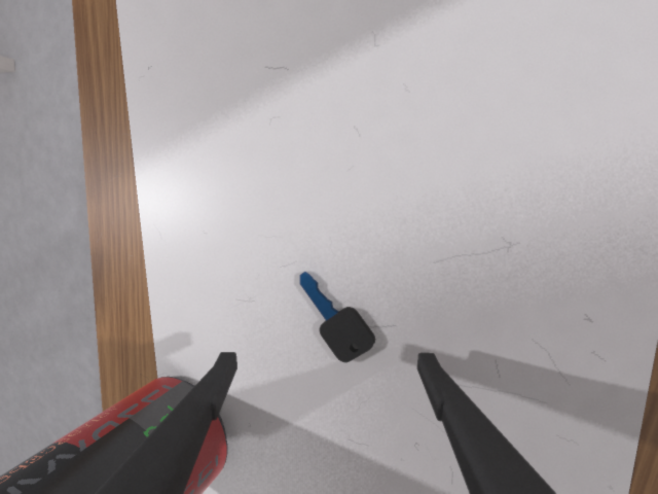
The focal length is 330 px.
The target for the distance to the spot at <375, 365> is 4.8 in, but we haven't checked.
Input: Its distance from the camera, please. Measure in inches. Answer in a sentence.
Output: Measured from the camera, the spot at <375, 365> is 5.6 in away.
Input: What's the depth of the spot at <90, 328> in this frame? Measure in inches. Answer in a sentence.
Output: The camera sees the spot at <90, 328> at a depth of 68.2 in.
